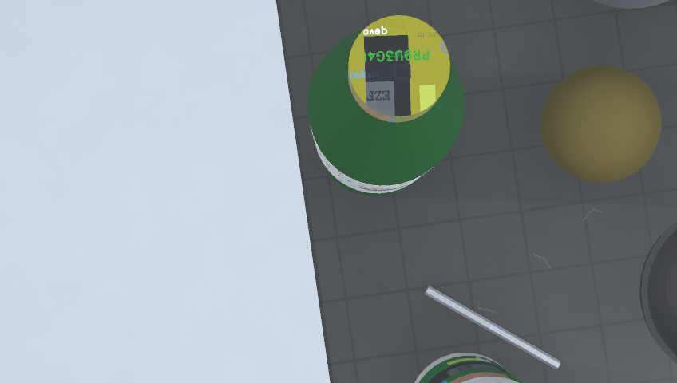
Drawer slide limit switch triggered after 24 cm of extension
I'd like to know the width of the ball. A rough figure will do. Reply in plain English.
Just about 6 cm.
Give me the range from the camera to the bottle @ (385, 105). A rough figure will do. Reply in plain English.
I'd say 32 cm.
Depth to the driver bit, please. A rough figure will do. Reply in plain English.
Around 54 cm.
